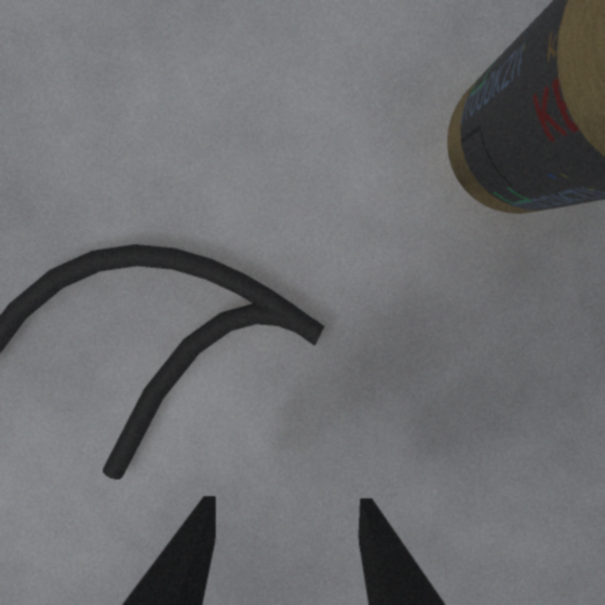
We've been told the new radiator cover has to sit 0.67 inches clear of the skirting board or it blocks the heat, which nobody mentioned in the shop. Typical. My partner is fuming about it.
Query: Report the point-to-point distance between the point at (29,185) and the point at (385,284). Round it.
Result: 5 inches.
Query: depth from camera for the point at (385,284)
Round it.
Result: 7 inches.
